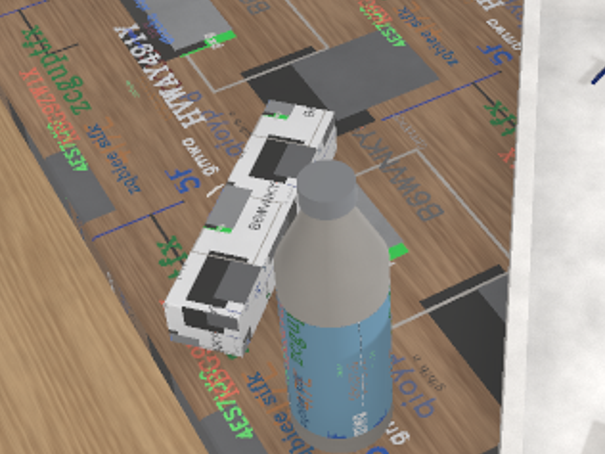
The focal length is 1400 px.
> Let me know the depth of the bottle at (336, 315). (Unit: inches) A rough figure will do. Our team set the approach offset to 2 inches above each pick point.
approximately 29 inches
